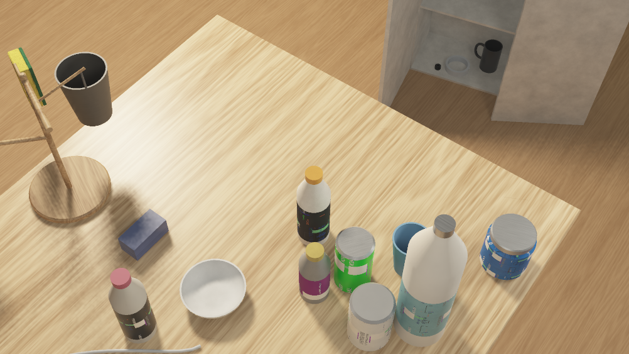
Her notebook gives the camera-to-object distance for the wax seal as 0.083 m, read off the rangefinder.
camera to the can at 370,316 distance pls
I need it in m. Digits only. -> 1.22
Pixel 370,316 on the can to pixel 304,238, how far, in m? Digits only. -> 0.24
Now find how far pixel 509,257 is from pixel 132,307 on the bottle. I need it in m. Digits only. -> 0.63
